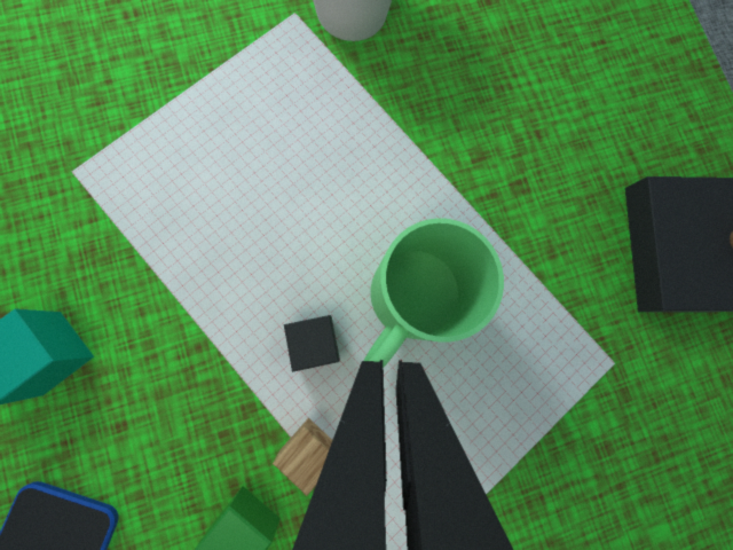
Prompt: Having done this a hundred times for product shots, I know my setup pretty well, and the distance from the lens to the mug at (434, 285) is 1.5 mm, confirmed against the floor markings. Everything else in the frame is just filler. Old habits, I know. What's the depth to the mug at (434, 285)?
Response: Roughly 312 mm. The 1.5 mm figure must have the wrong number or unit.

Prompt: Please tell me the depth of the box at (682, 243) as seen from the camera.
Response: 306 mm

